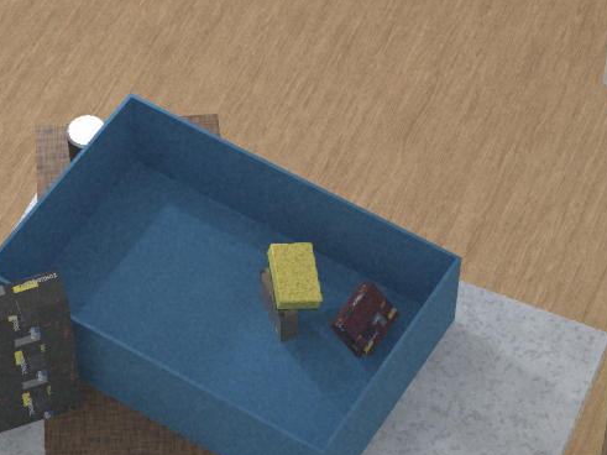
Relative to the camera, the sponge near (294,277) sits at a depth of 11.2 ft.
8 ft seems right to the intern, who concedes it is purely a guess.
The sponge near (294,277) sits 11.2 ft from the camera.
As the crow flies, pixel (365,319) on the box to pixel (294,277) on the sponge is 0.4 ft.
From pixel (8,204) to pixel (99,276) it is 3.4 ft.
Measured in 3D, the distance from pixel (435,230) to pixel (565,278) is 0.9 ft.
